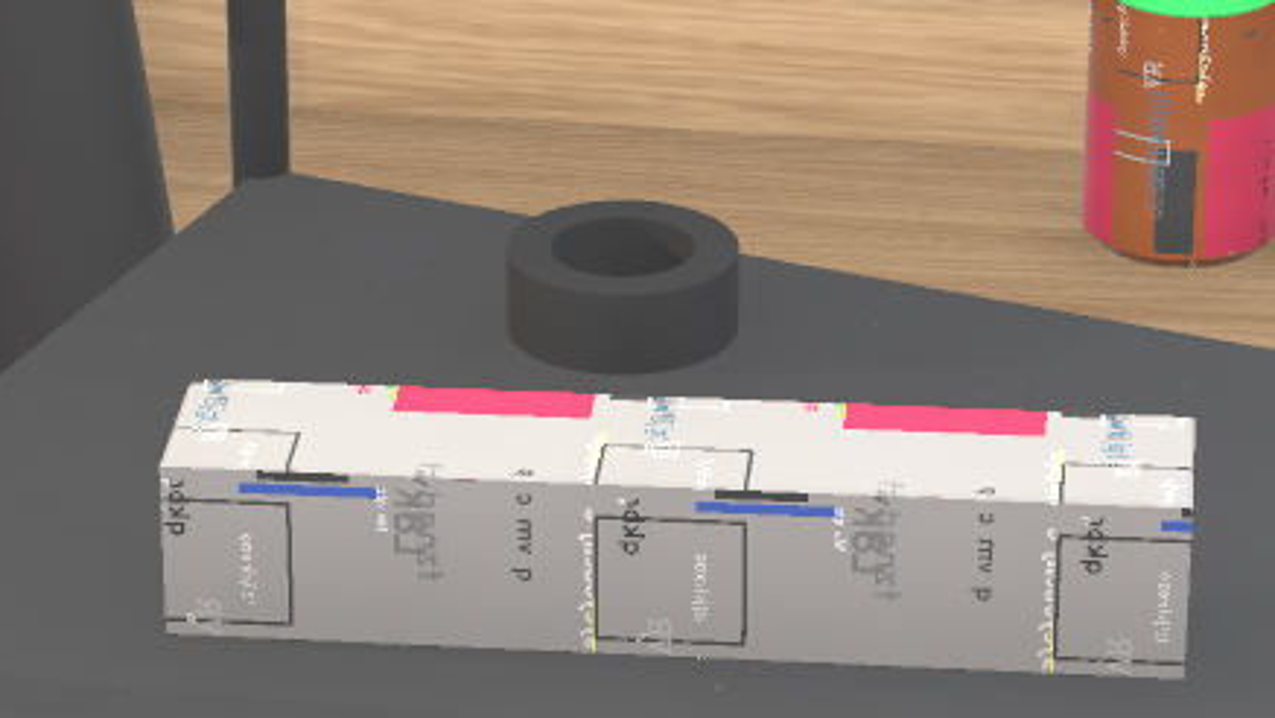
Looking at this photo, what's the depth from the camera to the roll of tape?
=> 1.289 m
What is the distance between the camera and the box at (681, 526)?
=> 1.164 m
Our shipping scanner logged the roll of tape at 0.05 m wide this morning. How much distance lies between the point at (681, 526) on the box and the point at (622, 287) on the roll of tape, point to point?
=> 0.136 m
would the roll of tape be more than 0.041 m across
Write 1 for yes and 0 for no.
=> 1
